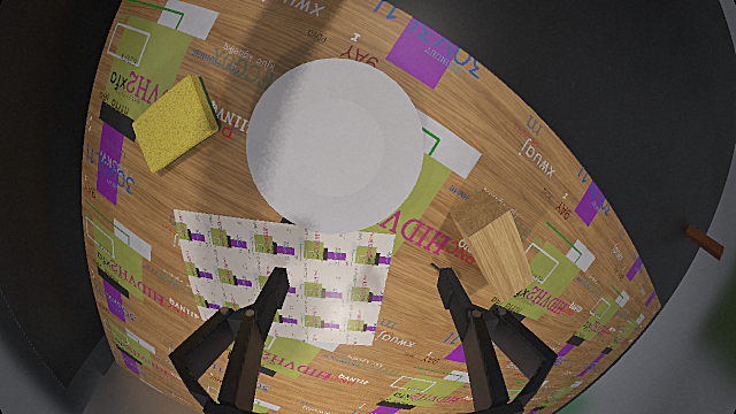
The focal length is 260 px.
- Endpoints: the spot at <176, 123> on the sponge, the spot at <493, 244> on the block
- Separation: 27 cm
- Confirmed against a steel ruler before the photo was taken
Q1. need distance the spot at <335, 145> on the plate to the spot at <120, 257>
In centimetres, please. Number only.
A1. 33

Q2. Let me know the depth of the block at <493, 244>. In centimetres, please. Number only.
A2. 18

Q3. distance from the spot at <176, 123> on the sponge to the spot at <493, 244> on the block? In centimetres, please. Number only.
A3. 27

